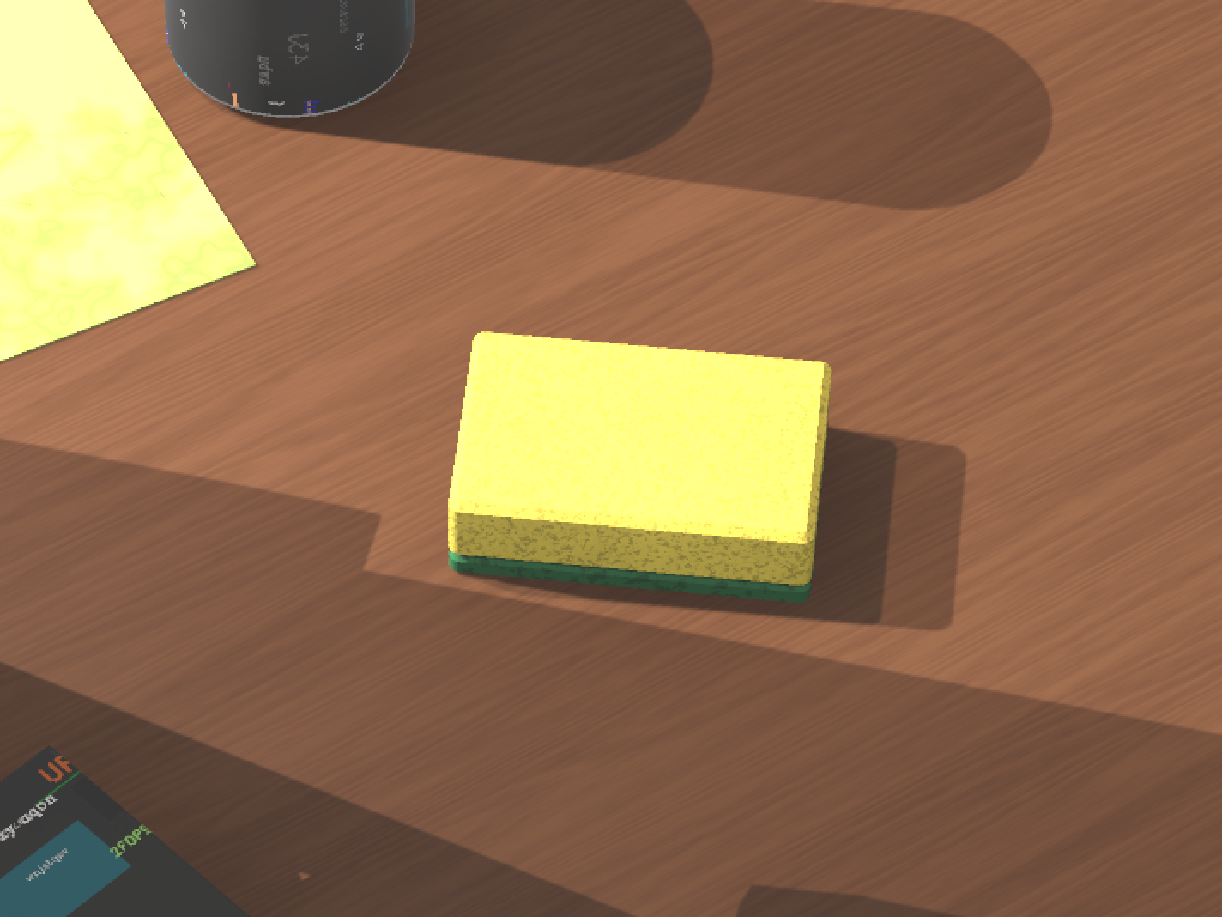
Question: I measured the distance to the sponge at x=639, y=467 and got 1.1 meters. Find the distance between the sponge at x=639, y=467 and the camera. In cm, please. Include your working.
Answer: Depth ≈ 110.0 cm, as given
Answer: 110.0 cm
